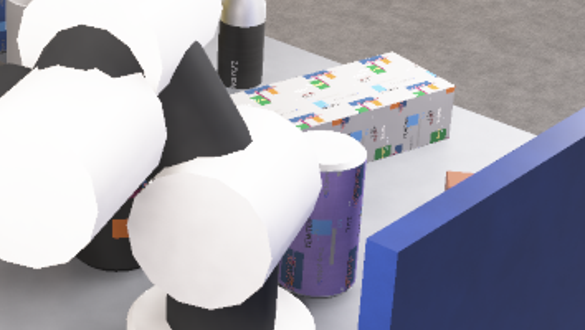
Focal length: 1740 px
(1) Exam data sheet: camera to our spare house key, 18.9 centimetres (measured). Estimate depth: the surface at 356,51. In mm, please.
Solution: approx. 4165 millimeters
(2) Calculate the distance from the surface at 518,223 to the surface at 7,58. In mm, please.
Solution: approx. 844 millimeters
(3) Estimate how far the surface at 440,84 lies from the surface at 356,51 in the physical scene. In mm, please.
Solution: approx. 2530 millimeters
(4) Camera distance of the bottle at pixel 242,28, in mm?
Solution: approx. 1676 millimeters
